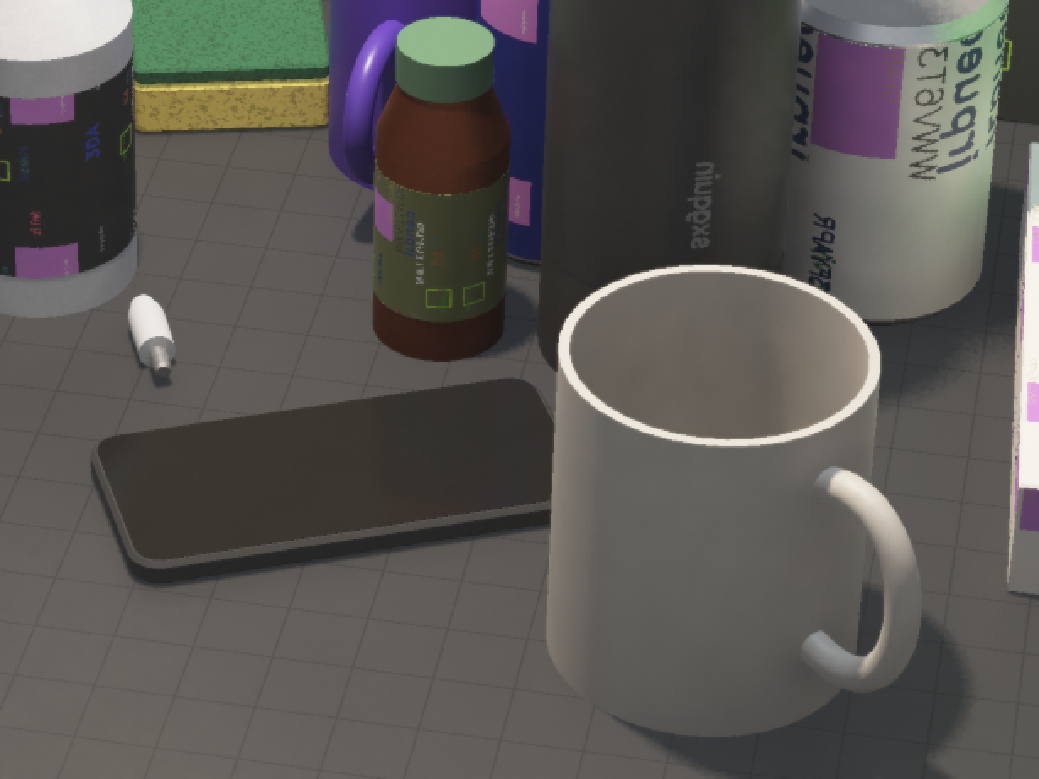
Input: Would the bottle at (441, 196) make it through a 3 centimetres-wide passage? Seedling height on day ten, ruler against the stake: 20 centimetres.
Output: no
